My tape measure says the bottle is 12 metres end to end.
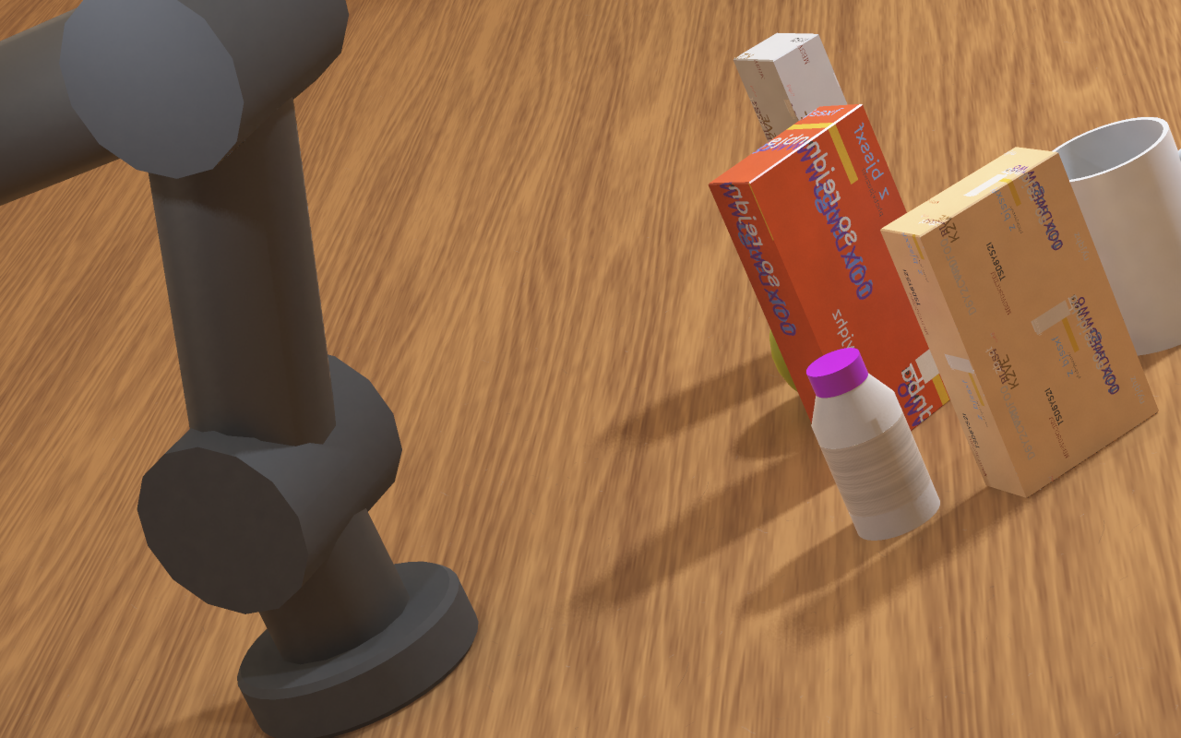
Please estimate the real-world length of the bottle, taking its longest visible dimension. About 0.1 metres, going by the photo. Is 12 metres a typo?
